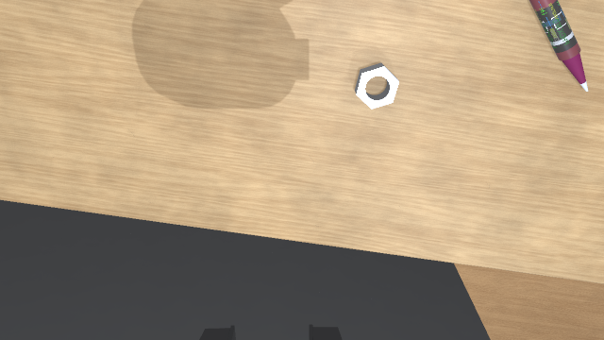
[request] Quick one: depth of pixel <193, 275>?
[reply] 33.2in.
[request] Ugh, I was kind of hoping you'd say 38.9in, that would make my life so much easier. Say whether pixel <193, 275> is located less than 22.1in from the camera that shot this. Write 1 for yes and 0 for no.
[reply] 0
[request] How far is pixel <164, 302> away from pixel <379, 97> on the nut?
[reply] 24.1in.
